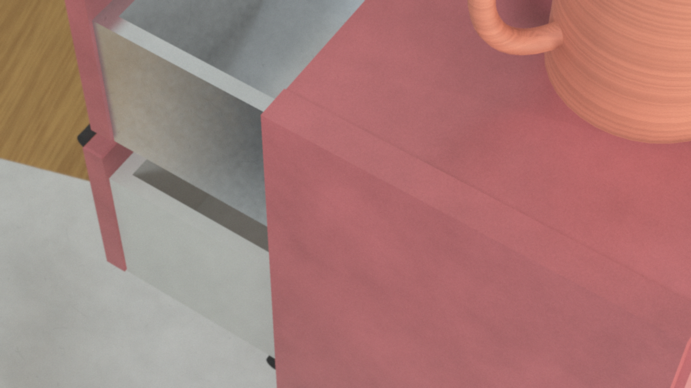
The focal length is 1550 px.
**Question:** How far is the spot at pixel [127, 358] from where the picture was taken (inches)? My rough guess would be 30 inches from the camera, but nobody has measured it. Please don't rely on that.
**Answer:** 48.3

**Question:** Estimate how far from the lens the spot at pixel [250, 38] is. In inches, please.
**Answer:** 29.9

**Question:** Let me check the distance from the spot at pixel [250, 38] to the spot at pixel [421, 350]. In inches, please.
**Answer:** 7.9

